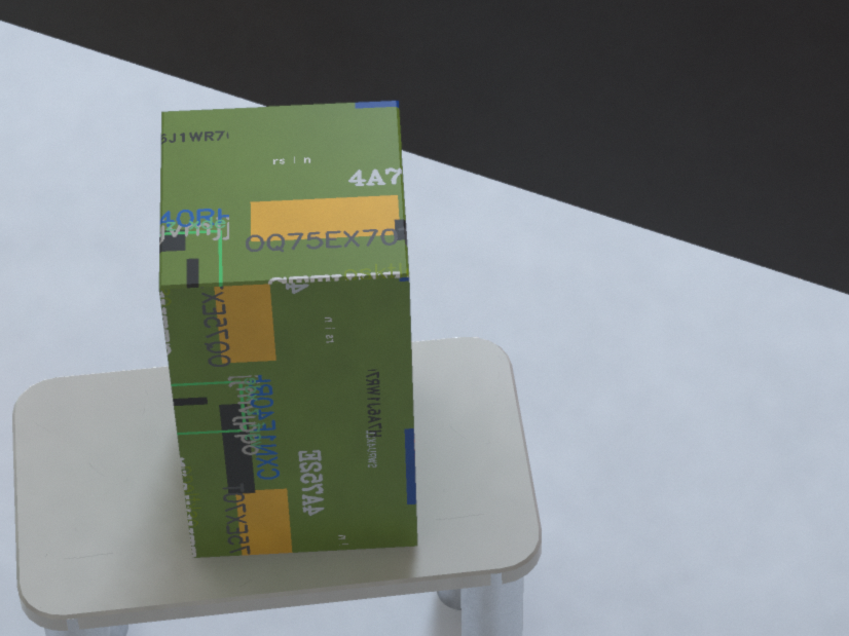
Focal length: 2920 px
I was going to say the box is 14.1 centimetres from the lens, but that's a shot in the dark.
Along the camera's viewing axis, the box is 83 centimetres out.
